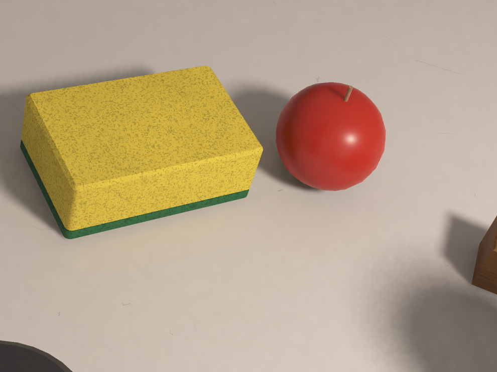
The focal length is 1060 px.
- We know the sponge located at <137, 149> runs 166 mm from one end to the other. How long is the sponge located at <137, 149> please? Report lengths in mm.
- The stated value is 166 mm.
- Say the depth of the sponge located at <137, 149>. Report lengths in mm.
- That's 774 mm.
